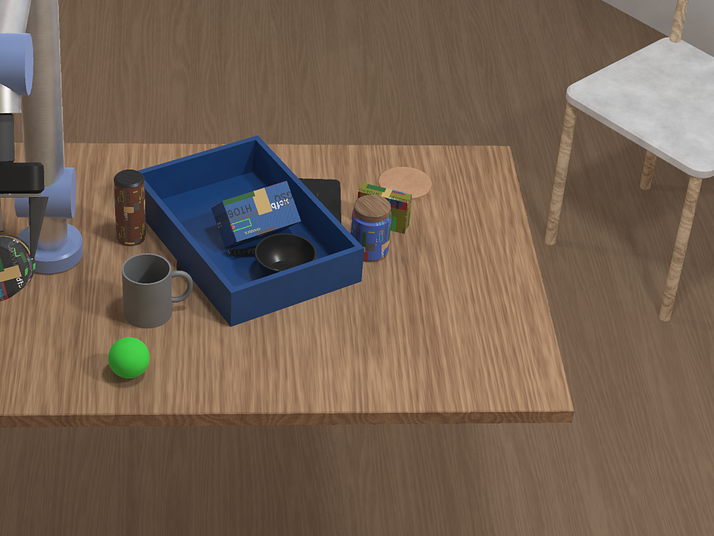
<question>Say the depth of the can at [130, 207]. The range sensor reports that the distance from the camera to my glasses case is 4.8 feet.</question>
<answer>9.8 feet</answer>
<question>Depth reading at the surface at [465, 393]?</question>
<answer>9.2 feet</answer>
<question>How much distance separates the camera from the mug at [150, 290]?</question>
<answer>9.3 feet</answer>
